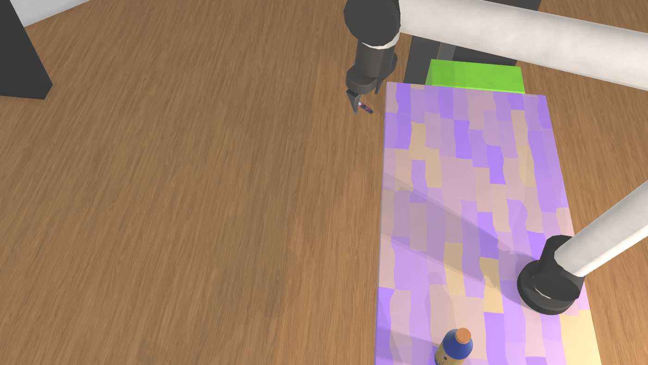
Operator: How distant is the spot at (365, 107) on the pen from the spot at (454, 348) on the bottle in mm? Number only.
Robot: 547
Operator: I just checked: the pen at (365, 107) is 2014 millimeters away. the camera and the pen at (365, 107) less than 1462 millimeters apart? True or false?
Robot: false
